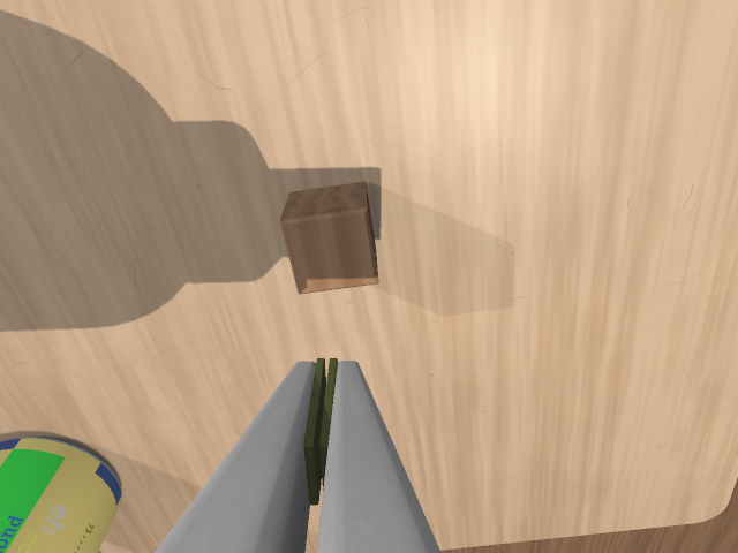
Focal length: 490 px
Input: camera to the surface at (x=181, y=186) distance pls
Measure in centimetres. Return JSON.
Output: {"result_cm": 16.8}
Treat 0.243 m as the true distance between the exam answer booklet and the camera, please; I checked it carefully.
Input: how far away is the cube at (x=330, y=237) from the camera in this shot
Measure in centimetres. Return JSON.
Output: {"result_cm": 15}
